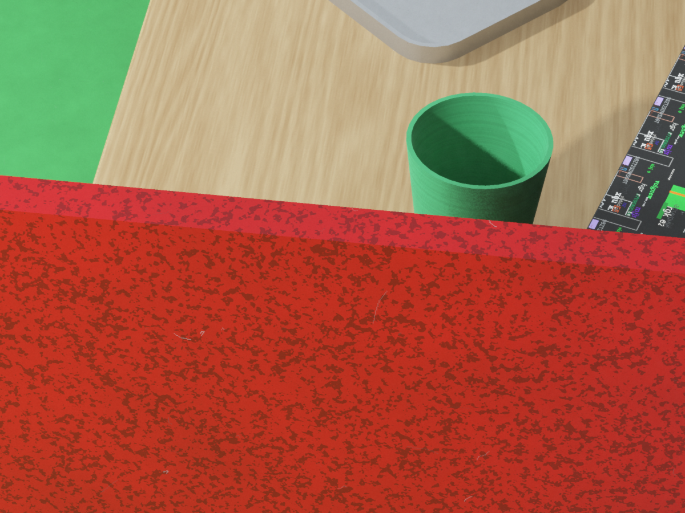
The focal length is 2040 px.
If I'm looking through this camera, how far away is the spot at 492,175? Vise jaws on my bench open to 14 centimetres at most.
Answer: 128.2 centimetres
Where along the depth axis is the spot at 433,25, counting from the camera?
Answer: 147.8 centimetres
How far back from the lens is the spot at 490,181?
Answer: 128.6 centimetres
